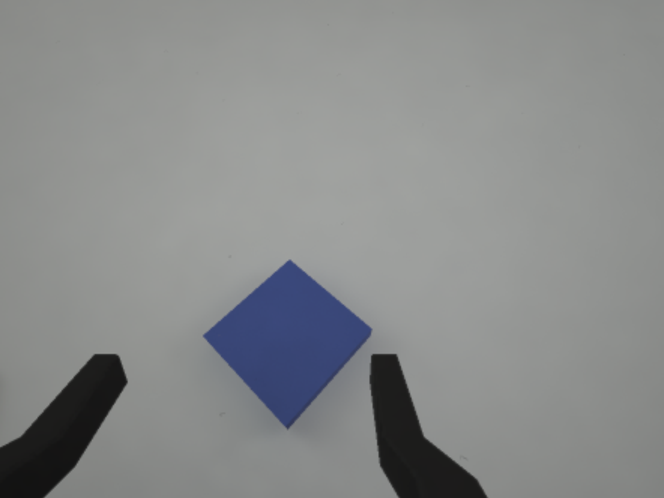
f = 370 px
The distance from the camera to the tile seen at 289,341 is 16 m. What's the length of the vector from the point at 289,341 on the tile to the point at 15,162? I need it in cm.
~21.3 centimeters.
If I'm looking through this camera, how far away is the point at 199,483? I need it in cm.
~14 centimeters.
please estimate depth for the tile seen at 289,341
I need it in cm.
Roughly 15.9 centimeters. The 16 m figure must have the wrong number or unit.
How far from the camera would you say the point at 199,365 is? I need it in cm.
~16.3 centimeters.
